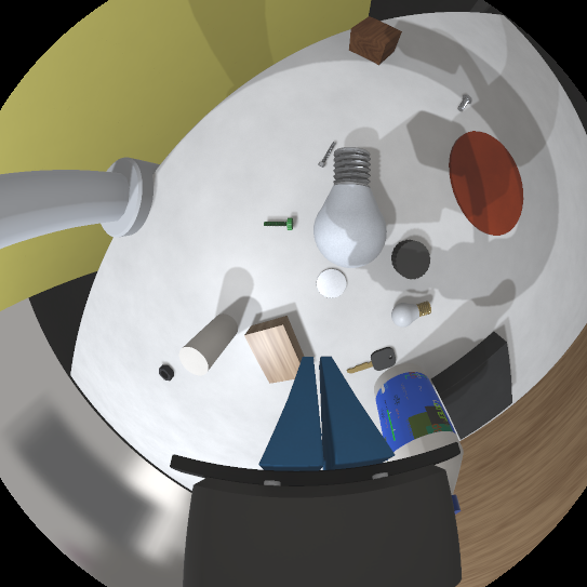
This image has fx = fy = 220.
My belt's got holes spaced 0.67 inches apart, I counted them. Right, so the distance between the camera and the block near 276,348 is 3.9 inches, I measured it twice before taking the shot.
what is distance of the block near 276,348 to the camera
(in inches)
3.9 inches from the camera.
